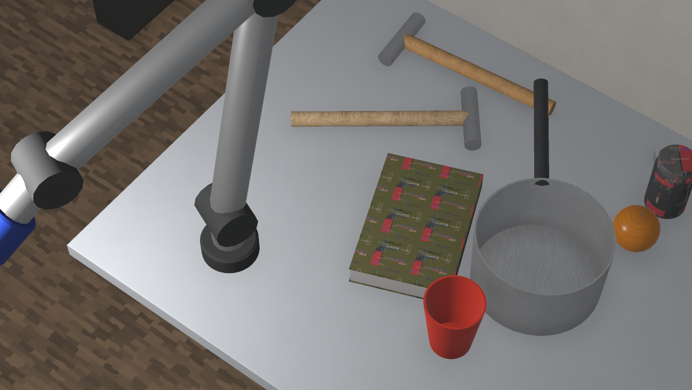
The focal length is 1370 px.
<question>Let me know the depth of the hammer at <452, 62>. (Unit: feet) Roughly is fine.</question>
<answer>Roughly 7 feet.</answer>
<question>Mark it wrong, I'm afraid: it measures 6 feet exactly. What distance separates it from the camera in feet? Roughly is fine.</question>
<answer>6 feet.</answer>
